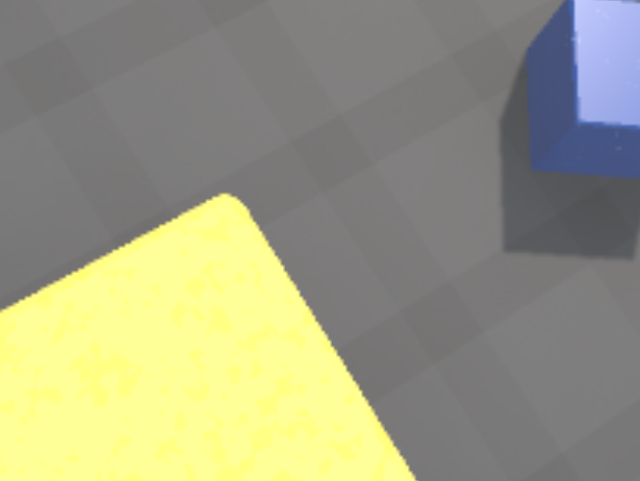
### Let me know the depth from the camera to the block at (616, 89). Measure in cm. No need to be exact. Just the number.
24

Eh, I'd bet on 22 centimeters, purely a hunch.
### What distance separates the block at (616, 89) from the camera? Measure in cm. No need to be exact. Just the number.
24

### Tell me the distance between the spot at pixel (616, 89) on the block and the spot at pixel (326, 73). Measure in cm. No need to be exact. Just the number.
6

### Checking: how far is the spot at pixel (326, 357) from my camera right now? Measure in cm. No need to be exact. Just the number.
21

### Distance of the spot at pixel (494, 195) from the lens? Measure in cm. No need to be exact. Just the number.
26

